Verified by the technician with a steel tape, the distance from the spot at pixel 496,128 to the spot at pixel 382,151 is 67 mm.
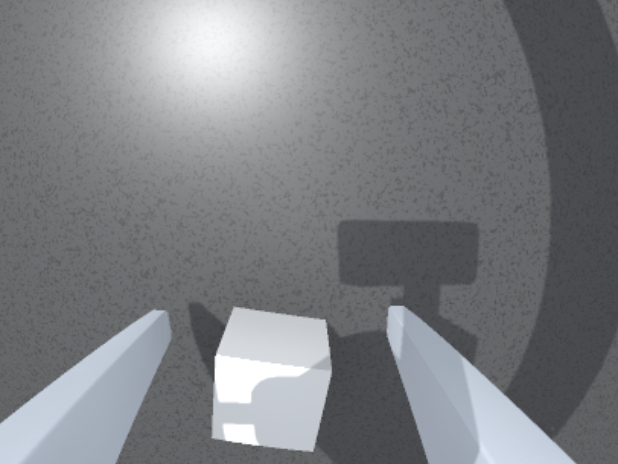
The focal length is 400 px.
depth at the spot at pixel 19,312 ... 219 mm.
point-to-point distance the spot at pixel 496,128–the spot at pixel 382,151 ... 67 mm.
